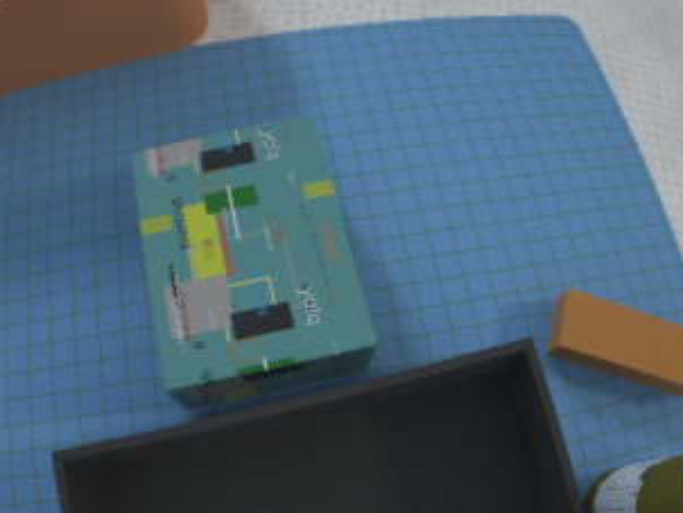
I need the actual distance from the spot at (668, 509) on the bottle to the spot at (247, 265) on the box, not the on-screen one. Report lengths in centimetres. 23.2 centimetres.
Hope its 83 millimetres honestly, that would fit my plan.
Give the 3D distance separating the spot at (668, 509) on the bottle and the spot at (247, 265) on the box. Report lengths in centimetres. 23.2 centimetres.
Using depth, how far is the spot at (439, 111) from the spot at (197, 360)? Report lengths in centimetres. 23.9 centimetres.
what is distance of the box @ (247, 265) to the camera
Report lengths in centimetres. 29.9 centimetres.
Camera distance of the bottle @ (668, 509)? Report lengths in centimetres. 23.1 centimetres.
